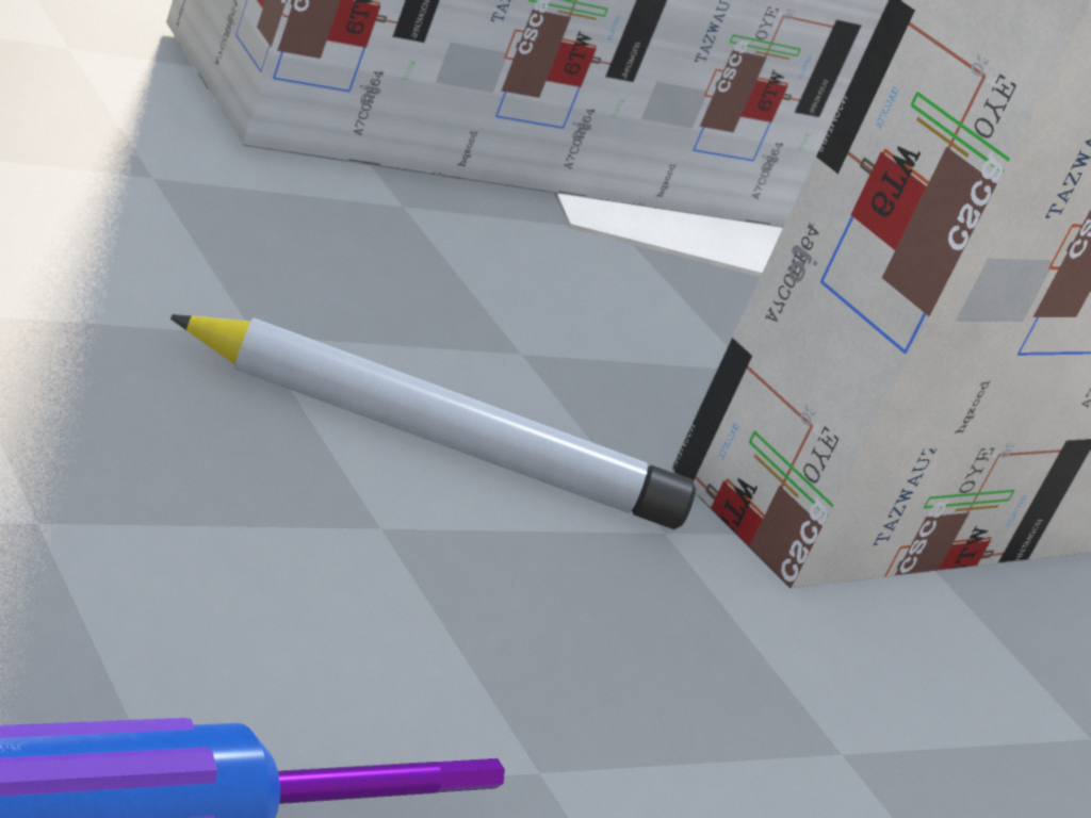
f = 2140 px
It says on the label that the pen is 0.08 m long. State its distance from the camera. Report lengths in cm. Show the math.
Real size = 8.0 cm (from the question)
Edges: (171, 316), (690, 508)
Size in the image = √((690 − 171)² + (508 − 316)²) = 553 px
Depth = focal length × real size / size in the image = 2140 × 8.0 / 553 = 31.0 cm
